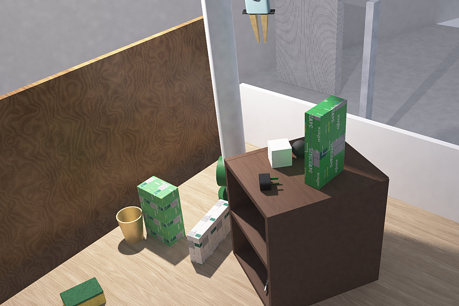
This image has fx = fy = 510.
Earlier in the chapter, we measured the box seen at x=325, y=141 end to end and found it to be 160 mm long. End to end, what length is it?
160 mm end to end.
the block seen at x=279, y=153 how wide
45 mm
